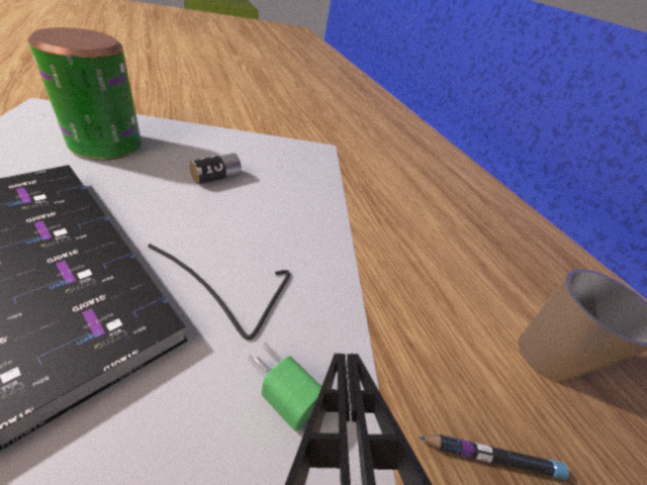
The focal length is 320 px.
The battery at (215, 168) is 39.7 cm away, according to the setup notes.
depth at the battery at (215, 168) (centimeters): 39.7
